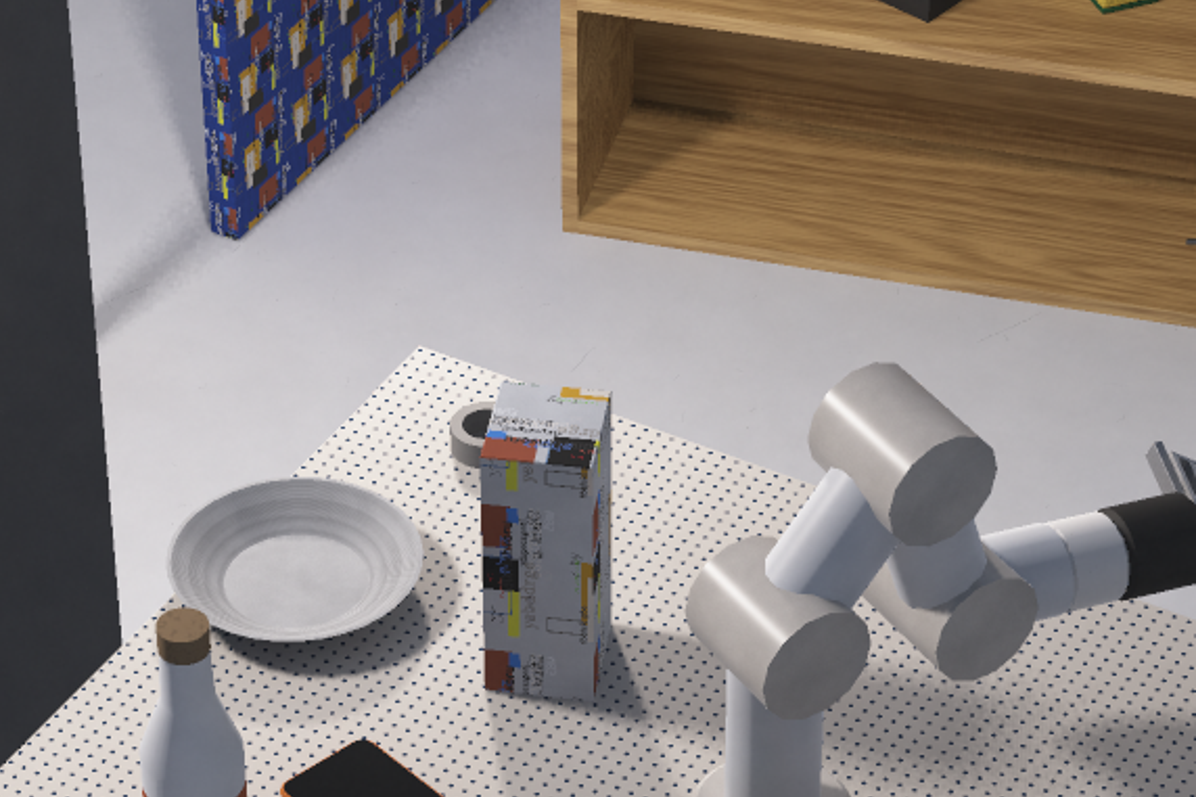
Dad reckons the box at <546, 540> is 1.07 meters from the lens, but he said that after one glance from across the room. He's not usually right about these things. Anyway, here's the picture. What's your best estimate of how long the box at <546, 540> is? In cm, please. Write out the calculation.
Distance from the camera: about 287.2 cm
Opposite edges: (546, 385), (546, 695)
Apparent size = 695 - 385 = 310 px
Focal length: about 4680 px
Real size = distance from the camera * apparent size / focal length = 287.2 * 310 / 4680 = 19.0 cm
